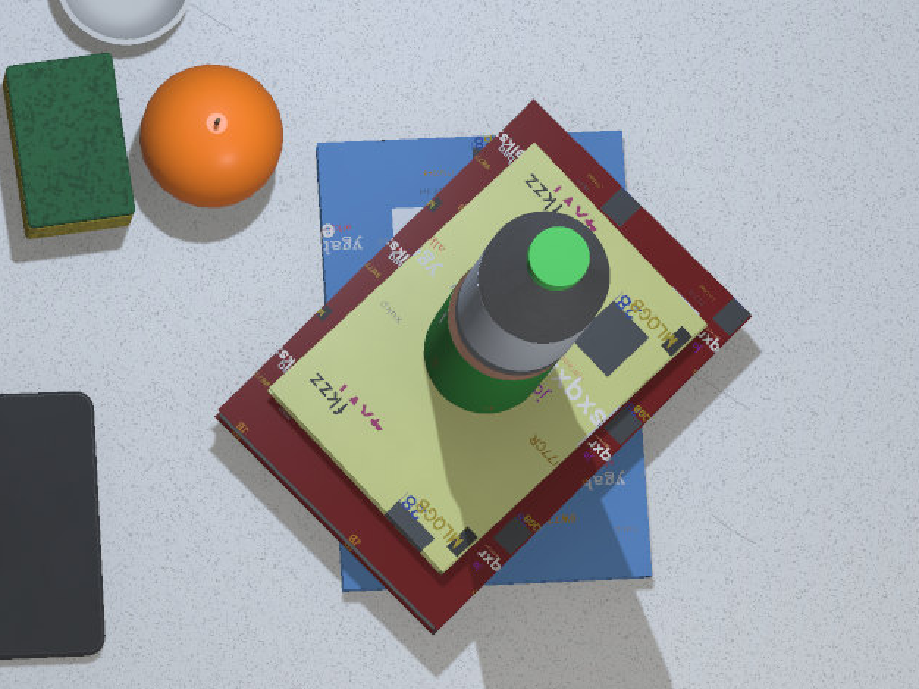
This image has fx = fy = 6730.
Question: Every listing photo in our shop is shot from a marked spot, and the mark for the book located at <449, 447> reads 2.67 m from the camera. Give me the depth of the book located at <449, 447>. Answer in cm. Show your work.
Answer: Depth = 267.0 cm (as stated)
No estimate is needed, so the answer is 267.0 cm.
